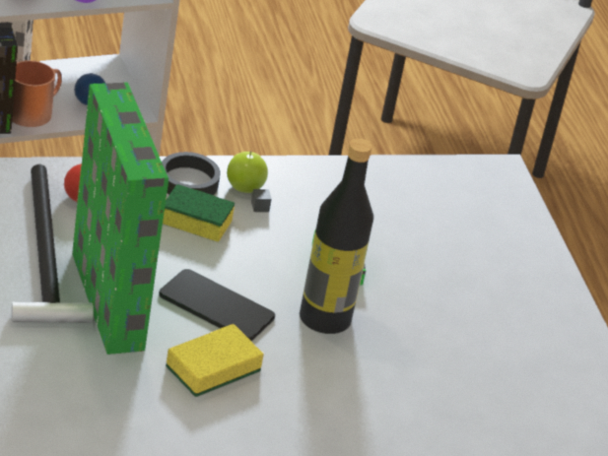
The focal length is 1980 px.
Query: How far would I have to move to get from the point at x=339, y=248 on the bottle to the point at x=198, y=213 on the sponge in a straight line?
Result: Between the point at x=339, y=248 on the bottle and the point at x=198, y=213 on the sponge, the distance is 0.3m.
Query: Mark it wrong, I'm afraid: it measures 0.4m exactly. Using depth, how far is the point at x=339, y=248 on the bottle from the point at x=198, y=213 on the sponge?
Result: The distance from the point at x=339, y=248 on the bottle to the point at x=198, y=213 on the sponge is 0.4m.
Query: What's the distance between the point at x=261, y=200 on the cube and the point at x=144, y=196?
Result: As the crow flies, the point at x=261, y=200 on the cube to the point at x=144, y=196 is 0.63m.
